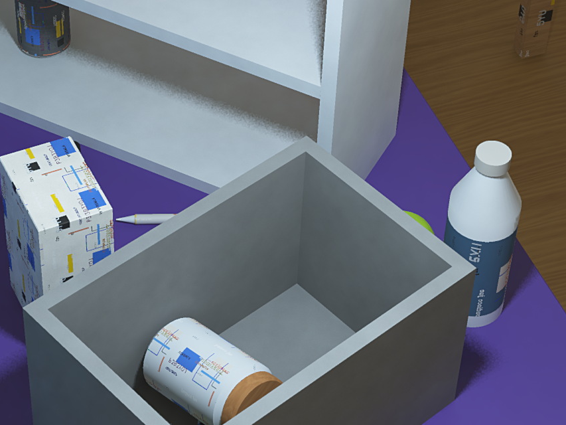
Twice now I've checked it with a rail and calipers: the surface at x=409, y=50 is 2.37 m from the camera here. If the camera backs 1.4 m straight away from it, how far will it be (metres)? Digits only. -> 3.77
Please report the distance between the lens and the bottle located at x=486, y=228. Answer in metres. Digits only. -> 1.19
